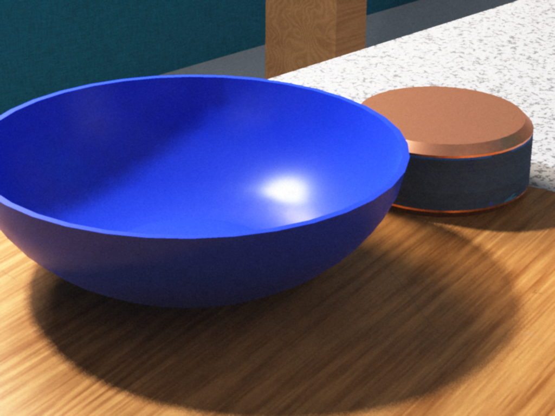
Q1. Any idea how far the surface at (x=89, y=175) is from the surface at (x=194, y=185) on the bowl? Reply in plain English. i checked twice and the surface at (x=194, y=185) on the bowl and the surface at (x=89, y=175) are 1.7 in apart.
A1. It comes to 1.7 in.

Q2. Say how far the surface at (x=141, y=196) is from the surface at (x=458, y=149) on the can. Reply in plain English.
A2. I get 5 in.

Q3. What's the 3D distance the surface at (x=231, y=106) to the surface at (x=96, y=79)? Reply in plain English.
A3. Straight line: 105 in.

